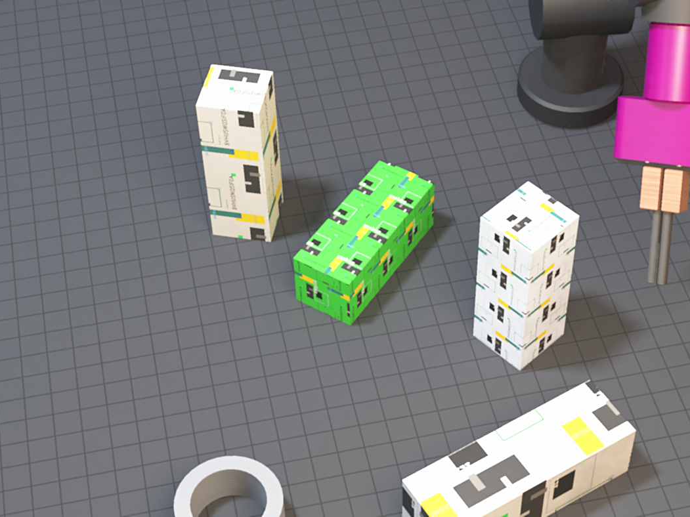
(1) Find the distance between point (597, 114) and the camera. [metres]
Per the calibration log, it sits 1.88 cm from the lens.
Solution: About 1.88 m, going by the photo. Is 1.88 cm a typo?
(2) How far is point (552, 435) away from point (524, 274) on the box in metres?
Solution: Approx. 0.16 m.
